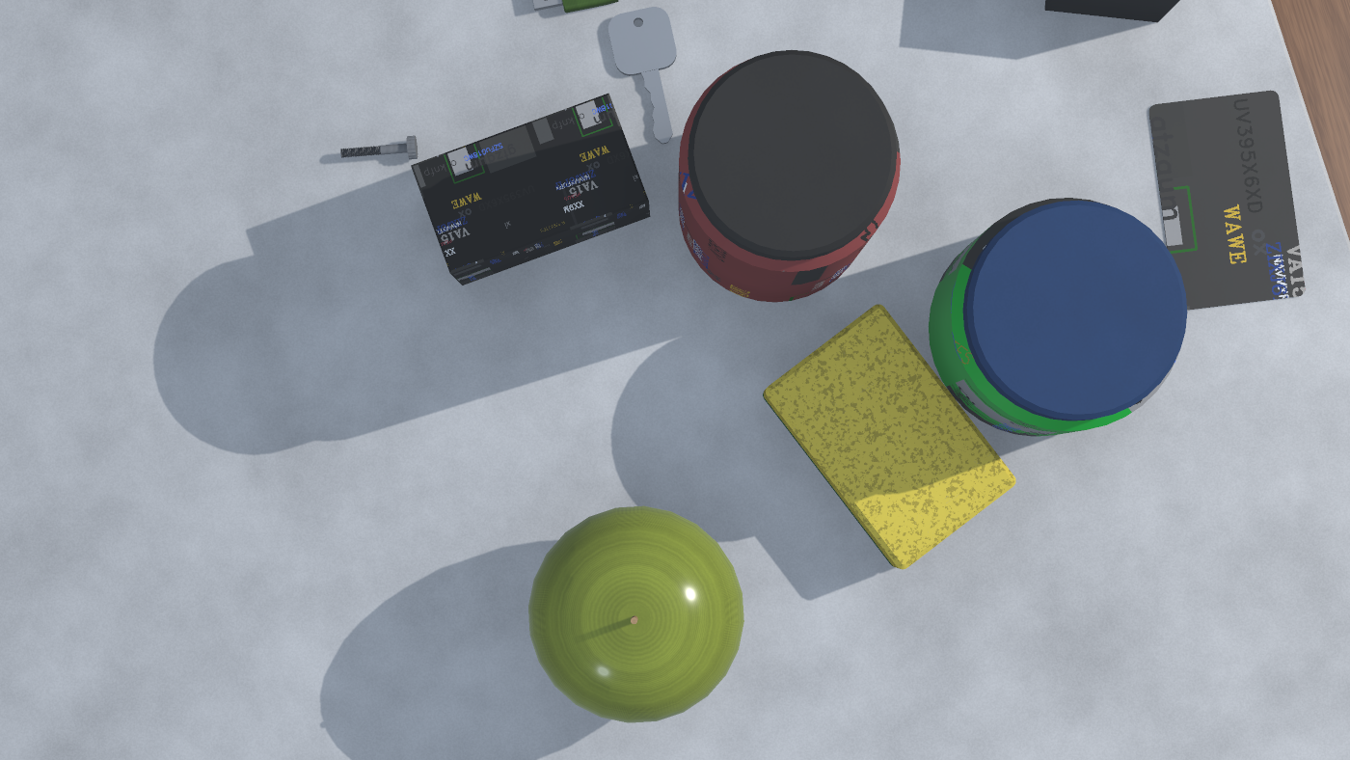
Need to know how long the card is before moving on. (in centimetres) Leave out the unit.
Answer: 9
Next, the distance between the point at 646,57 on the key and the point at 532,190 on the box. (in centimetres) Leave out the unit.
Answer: 9
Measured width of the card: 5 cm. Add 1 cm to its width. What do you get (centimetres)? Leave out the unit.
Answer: 6
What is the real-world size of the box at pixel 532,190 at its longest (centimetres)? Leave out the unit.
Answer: 8
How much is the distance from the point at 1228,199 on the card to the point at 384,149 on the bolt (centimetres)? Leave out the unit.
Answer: 32
